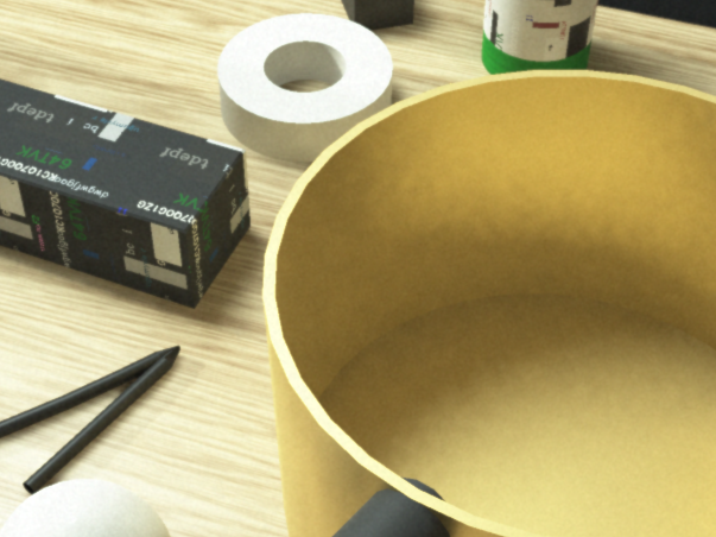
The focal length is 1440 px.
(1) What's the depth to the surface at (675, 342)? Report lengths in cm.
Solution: ~47.8 centimetres
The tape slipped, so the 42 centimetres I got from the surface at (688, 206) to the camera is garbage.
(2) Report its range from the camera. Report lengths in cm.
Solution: ~45 centimetres
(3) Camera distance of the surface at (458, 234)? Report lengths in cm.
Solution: ~46.8 centimetres
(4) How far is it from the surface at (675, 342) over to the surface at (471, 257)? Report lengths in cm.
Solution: ~7.3 centimetres
